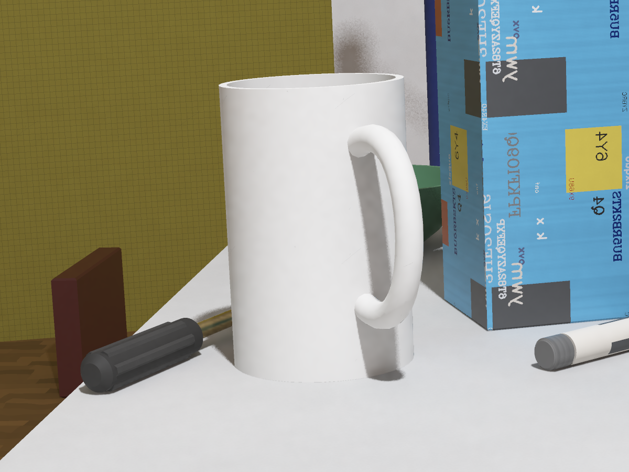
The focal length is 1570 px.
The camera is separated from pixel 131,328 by 3.48m.
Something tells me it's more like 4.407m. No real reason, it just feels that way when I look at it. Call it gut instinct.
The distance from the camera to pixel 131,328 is 3.48m.
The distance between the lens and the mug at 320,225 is 0.567m.
